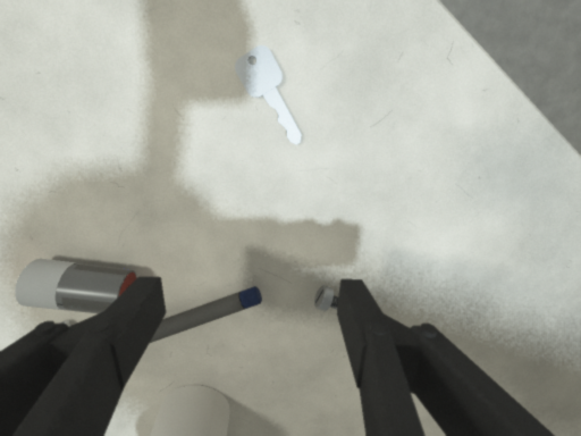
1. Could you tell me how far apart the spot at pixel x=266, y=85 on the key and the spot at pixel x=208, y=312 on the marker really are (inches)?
around 5.3 inches
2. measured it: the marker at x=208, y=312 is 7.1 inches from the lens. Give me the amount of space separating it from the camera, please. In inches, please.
7.1 inches
